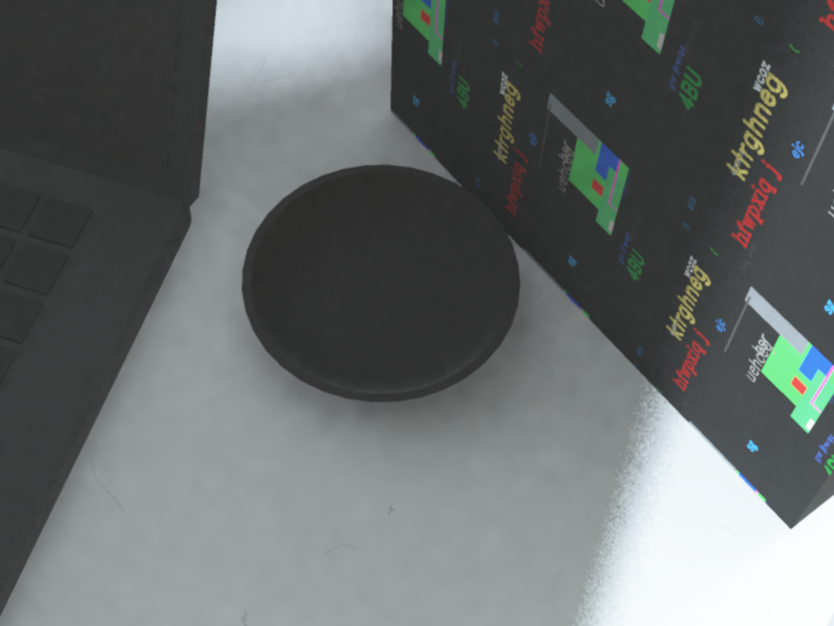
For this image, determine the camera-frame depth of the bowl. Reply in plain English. I'd say 46 centimetres.
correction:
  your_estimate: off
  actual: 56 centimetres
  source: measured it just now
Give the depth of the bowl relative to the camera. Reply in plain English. The camera is 56 centimetres from the bowl.
